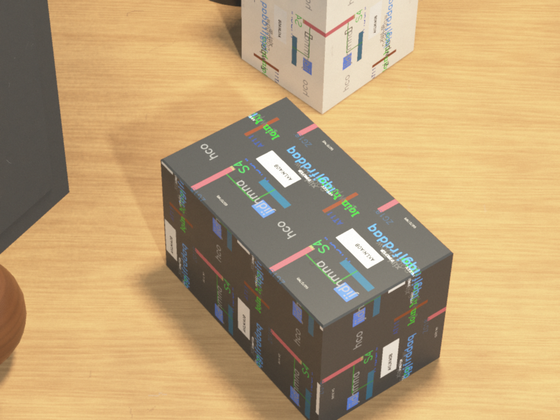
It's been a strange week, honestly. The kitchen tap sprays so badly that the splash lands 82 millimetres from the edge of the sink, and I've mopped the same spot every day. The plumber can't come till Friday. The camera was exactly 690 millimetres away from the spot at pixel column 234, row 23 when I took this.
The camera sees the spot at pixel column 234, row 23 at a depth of 690 millimetres.
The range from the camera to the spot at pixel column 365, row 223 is 542 millimetres.
